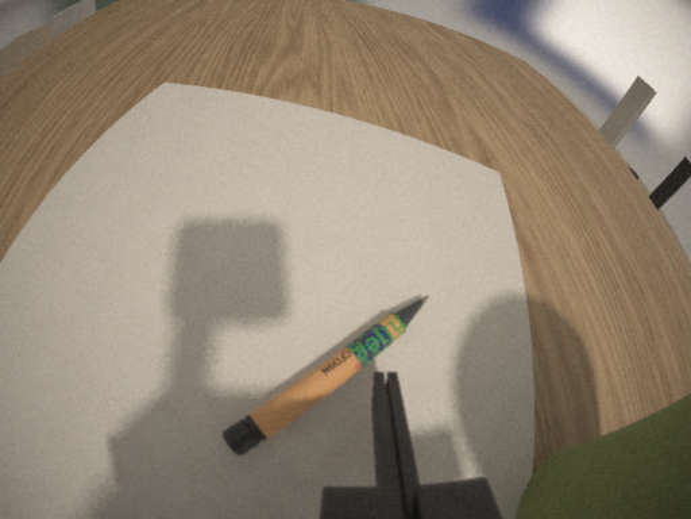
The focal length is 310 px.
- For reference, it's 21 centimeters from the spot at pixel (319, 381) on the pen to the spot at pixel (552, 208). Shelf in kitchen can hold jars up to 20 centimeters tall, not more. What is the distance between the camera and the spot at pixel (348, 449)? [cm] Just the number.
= 8.7
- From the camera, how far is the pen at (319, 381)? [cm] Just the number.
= 8.9
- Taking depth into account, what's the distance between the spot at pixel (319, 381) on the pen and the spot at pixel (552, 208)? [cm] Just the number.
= 21
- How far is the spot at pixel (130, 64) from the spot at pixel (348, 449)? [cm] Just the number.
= 32.4
